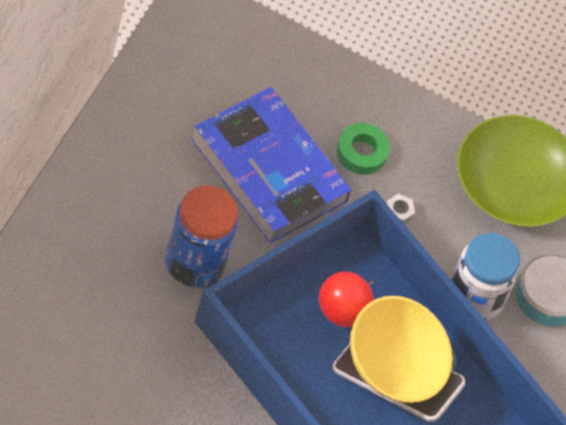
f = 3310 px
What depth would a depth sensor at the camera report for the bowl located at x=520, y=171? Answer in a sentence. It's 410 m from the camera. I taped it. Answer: Roughly 410 centimetres. The 410 m figure must have the wrong number or unit.
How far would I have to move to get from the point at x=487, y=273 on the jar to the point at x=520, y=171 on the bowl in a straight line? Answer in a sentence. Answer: It's about 24 centimetres.
